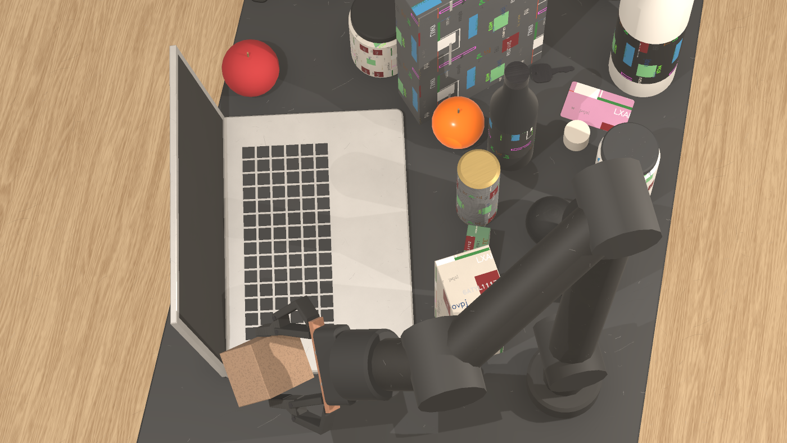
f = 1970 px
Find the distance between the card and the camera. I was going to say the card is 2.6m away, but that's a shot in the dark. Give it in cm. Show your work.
Real size ≈ 8.6 cm
Opposite edges: (566, 98), (628, 118)
Size in the image = √((628 - 566)² + (118 - 98)²) = 65 px
Depth = focal length · real size / size in the image = 1970 · 8.6 / 65 = 260.6 cm
